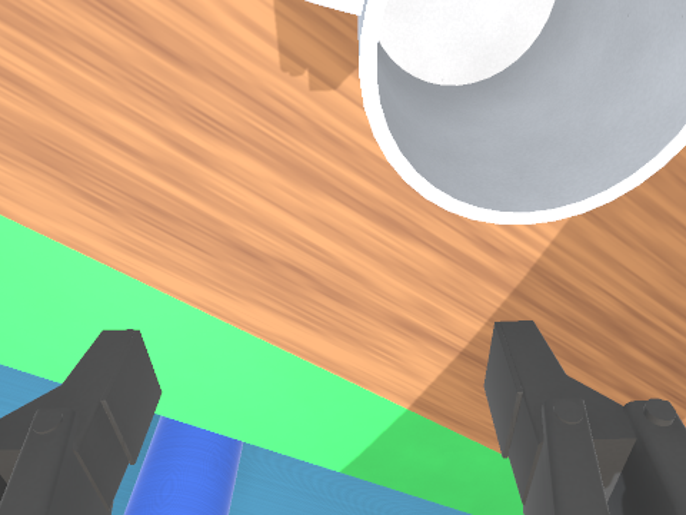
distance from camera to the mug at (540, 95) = 0.15 m
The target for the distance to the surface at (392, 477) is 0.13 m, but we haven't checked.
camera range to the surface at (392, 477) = 0.32 m
